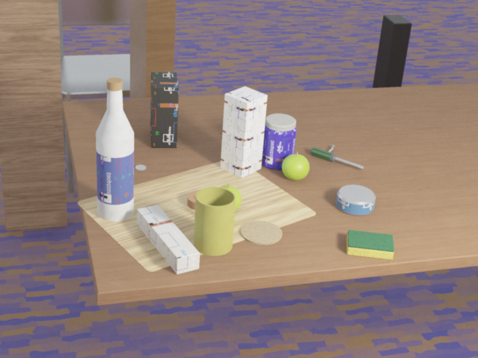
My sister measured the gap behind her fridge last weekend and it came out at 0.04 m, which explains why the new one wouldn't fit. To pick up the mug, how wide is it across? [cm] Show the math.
Depth ≈ 163.6 cm
Edge pixels: (194, 220), (233, 222)
Size in the image = √((233 − 194)² + (222 − 220)²) = 39 px
Focal length ≈ 840 px
Real size = depth × size in the image / focal length = 163.6 × 39 / 840 = 7.6 cm
